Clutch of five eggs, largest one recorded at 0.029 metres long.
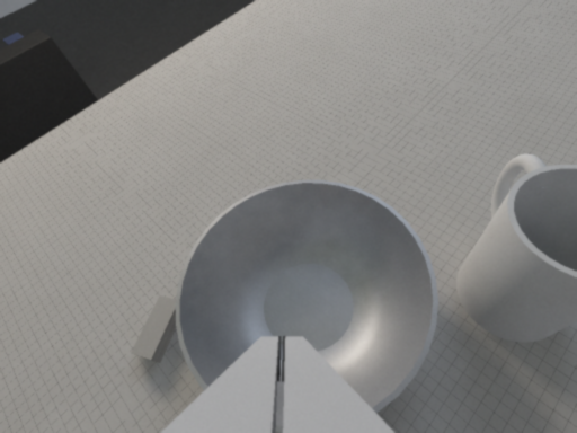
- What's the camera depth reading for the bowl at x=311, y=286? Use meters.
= 0.269
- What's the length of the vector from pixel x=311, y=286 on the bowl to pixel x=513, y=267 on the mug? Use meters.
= 0.141
